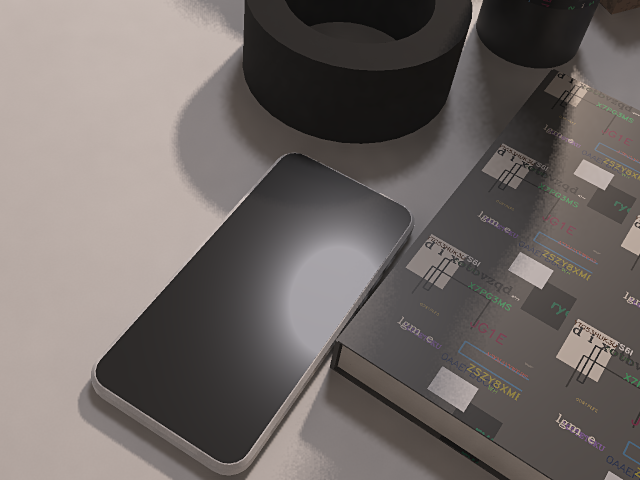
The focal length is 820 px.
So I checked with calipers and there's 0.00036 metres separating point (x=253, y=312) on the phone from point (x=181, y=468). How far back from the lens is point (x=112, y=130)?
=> ~0.401 metres
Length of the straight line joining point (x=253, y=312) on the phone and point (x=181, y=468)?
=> About 0.069 metres, going by the photo. Is 0.00036 metres a typo?
